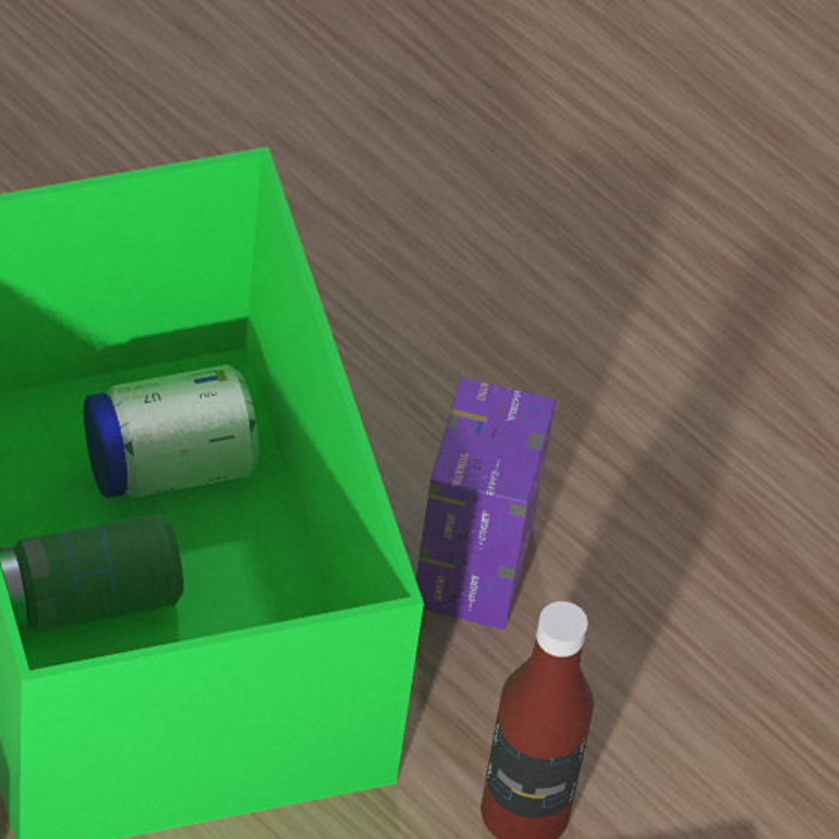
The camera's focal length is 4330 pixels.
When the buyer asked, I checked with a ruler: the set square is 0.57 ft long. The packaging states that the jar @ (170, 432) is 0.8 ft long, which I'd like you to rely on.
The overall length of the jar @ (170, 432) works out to 0.8 ft.
